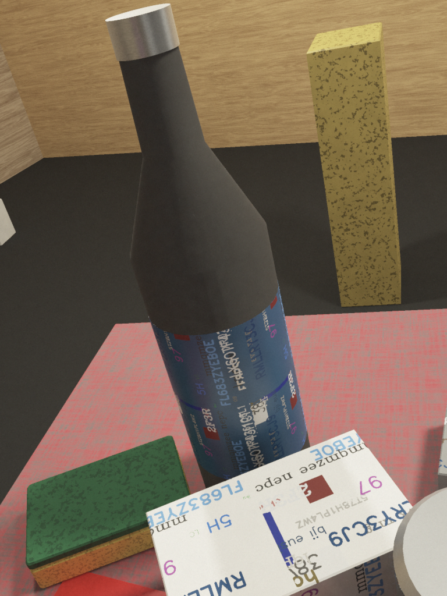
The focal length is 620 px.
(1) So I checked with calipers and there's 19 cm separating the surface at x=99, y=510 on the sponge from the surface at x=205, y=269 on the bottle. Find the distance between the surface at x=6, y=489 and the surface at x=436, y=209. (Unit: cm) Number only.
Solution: 186.1
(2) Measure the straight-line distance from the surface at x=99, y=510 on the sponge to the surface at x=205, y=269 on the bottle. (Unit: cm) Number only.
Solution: 19
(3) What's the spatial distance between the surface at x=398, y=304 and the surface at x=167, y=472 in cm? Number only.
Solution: 167.6
